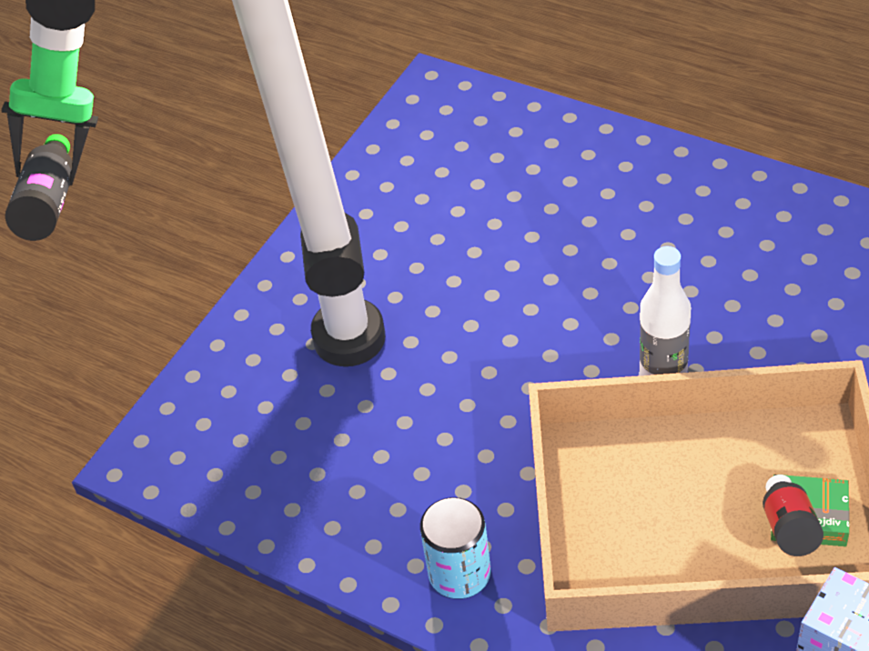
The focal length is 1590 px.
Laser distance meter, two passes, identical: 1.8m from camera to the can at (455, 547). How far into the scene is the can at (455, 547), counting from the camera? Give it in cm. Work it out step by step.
Distance = 180.0 cm (from the question)
Answer: 180.0 cm
